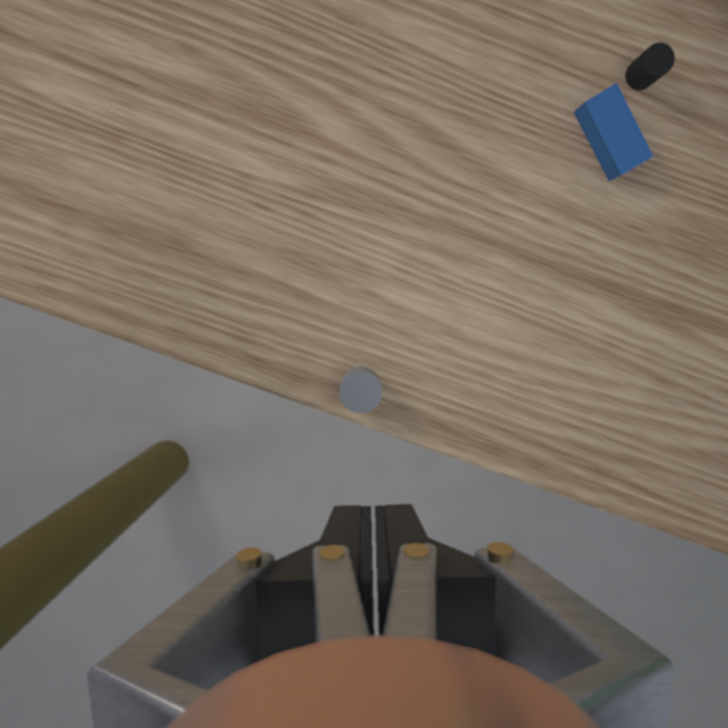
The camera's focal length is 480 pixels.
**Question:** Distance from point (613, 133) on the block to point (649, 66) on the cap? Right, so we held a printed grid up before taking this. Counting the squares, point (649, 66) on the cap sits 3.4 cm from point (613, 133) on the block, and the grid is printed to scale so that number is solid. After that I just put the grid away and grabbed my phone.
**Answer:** 3.4 cm.

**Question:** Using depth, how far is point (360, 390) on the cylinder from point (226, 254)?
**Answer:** Roughly 10.6 cm.

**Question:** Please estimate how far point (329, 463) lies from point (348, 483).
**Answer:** Roughly 5.8 cm.

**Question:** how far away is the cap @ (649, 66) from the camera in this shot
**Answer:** Roughly 24 cm.

